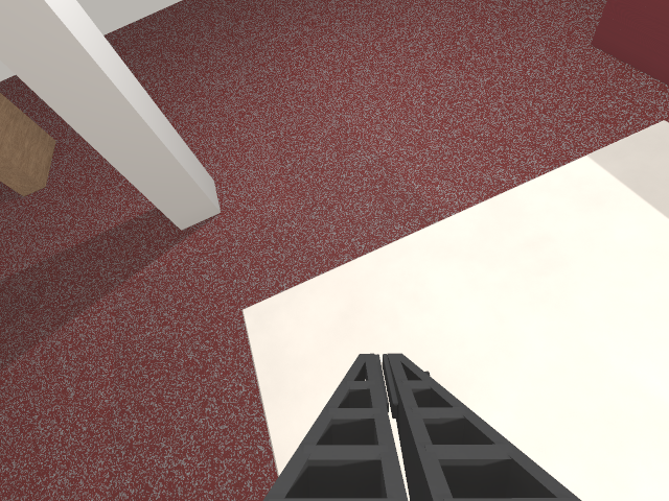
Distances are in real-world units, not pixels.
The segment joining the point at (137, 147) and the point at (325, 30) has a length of 181.7 cm.
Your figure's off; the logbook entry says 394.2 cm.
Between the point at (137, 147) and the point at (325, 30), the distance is 394.2 cm.
